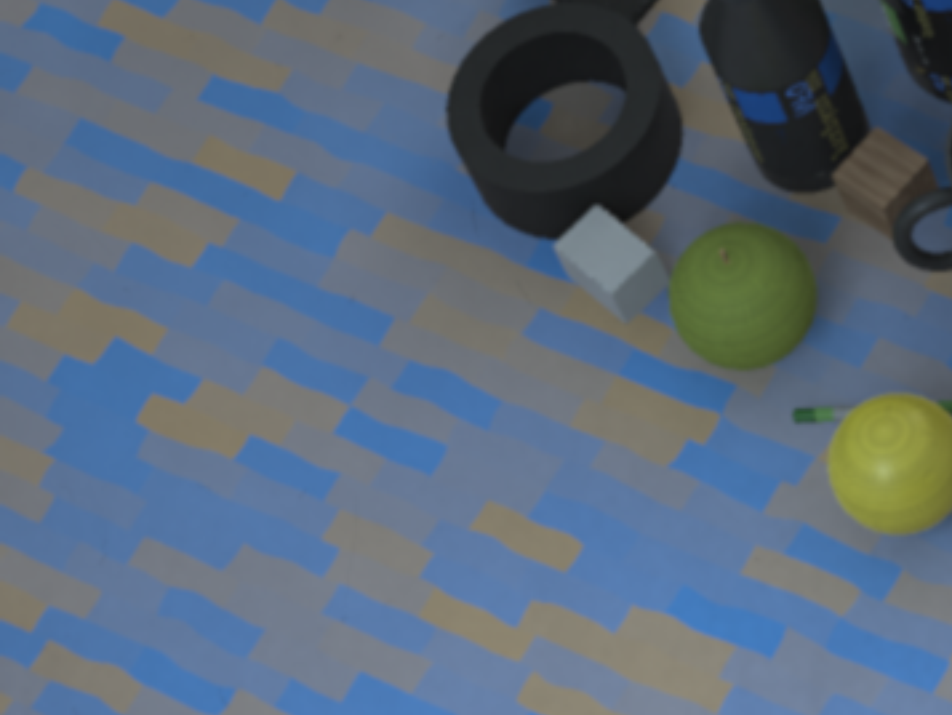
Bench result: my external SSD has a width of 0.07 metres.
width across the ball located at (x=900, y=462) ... 0.07 metres
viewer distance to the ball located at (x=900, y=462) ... 2.49 metres
